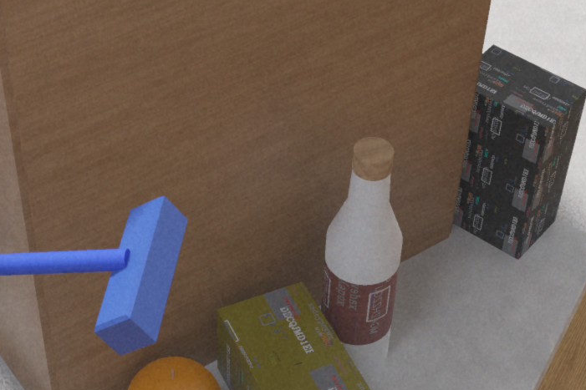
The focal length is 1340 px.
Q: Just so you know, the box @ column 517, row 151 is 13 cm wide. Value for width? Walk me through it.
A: Physical size = 13.0 cm, as given
So the width is 13.0 cm.
